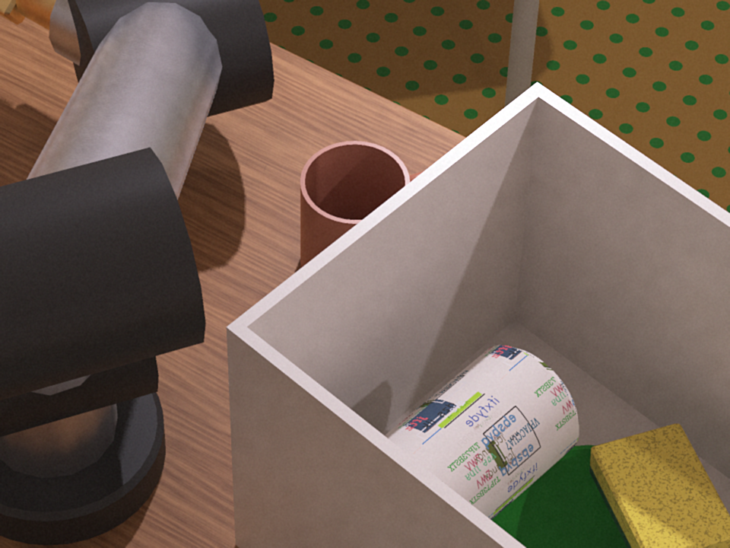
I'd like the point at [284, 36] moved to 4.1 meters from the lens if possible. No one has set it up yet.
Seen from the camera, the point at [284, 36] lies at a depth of 3 meters.
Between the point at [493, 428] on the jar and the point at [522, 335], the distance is 0.2 meters.
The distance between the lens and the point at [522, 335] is 1.6 meters.
